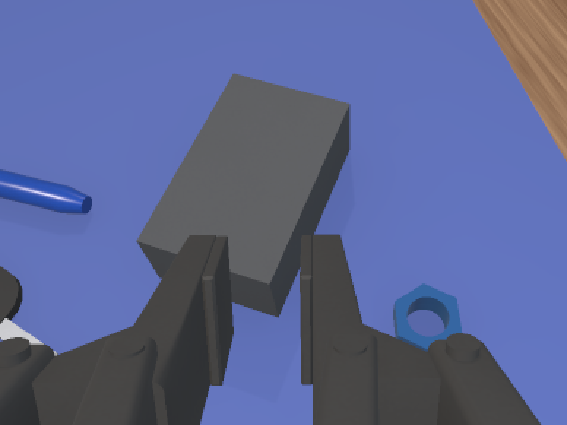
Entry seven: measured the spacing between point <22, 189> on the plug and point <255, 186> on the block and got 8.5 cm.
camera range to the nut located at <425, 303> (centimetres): 18.8
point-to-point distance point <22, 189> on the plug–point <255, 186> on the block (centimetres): 8.5
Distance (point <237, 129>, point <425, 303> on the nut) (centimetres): 8.2
